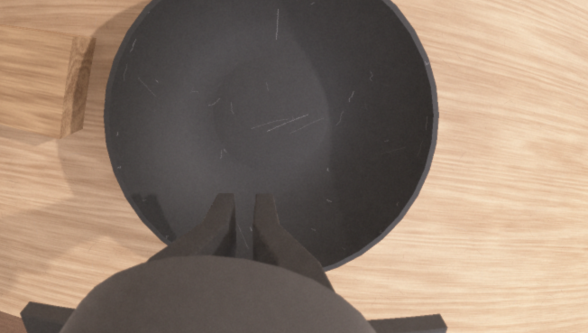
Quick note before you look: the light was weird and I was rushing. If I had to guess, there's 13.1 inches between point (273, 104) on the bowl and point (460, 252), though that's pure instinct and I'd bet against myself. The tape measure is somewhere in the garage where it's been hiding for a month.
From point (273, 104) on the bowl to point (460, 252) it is 6.5 inches.
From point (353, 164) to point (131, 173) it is 4.7 inches.
